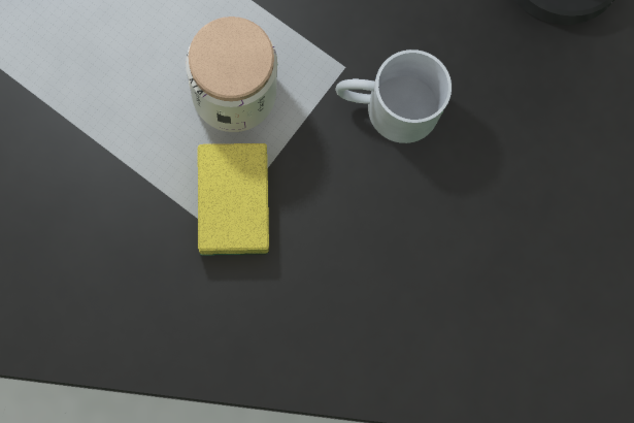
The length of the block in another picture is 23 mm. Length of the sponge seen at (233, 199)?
I'd say 110 mm.

